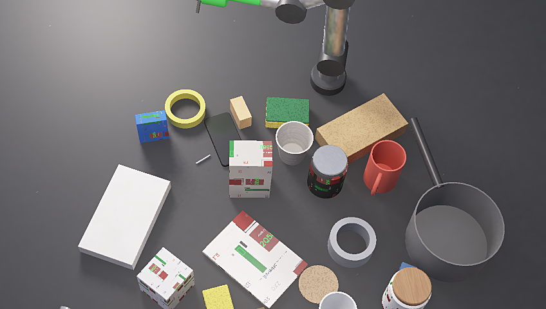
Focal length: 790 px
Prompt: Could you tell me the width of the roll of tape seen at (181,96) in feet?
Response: ~0.3 feet

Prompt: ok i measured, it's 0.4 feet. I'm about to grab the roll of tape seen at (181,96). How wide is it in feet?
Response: 0.4 feet

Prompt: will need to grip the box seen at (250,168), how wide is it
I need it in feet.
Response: ~0.4 feet

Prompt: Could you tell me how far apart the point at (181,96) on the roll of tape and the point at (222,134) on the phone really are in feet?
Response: ~0.6 feet

